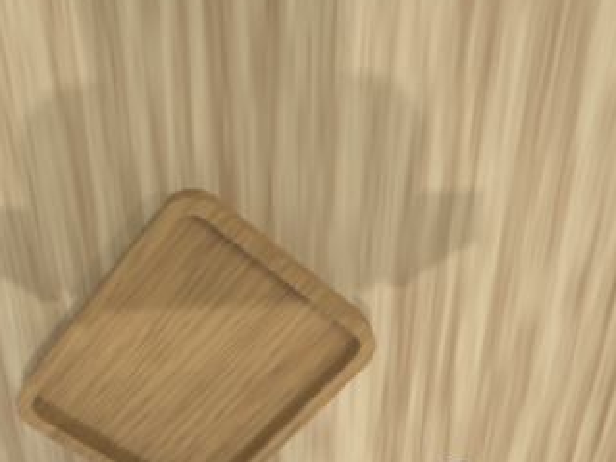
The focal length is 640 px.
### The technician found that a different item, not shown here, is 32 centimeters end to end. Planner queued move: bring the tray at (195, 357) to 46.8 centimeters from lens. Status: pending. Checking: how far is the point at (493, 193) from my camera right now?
22.1 centimeters

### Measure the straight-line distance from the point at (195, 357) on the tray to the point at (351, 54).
11.1 centimeters

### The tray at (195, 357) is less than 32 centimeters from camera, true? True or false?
true

